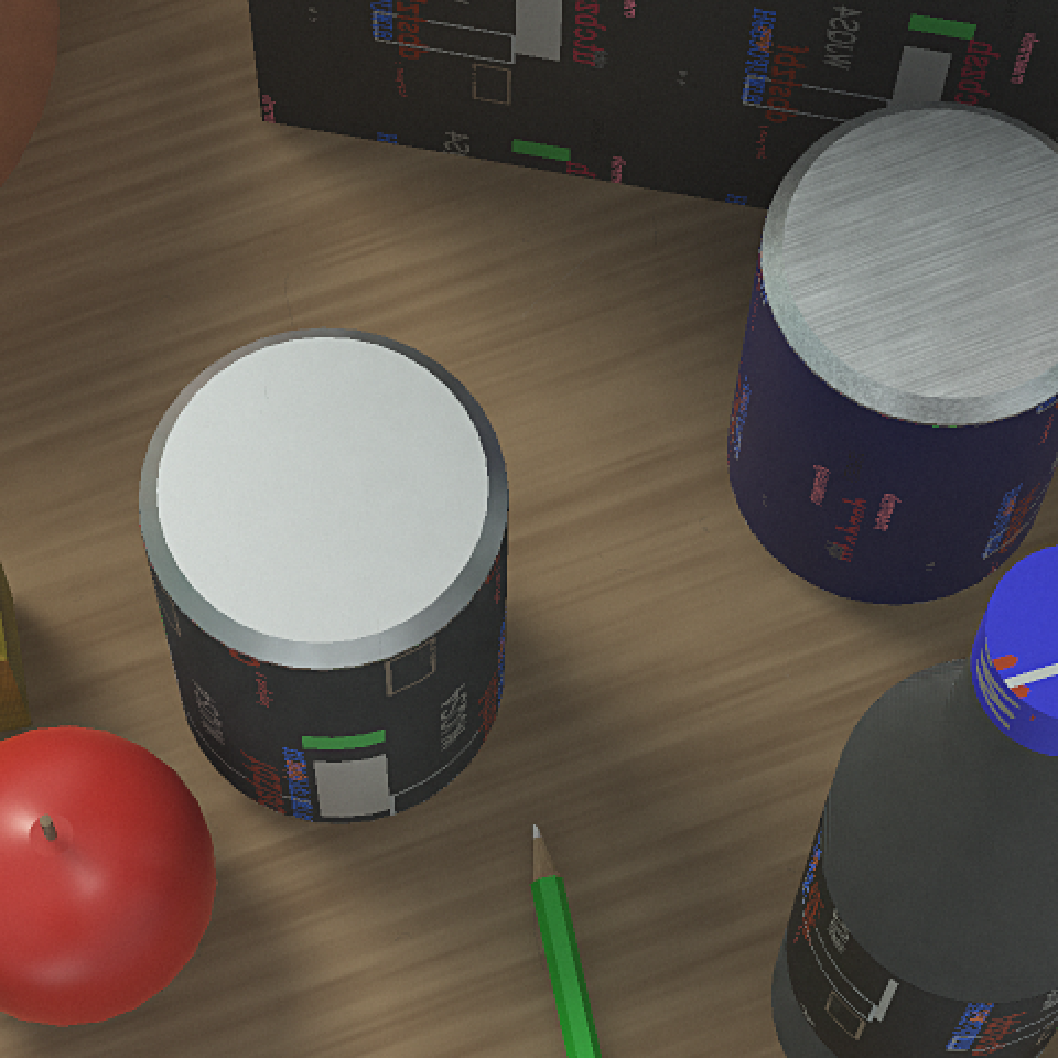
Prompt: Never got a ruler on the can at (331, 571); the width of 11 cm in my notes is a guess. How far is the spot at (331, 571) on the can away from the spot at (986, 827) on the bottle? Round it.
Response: 15 cm.

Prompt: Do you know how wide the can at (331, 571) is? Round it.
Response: 7 cm.

